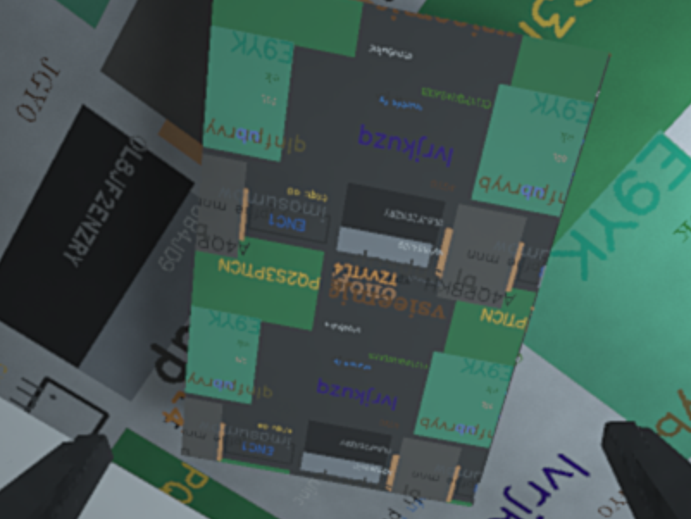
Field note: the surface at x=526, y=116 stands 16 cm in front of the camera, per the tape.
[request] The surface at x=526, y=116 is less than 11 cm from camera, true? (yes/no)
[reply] no
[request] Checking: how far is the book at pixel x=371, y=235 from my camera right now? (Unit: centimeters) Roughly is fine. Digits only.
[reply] 18
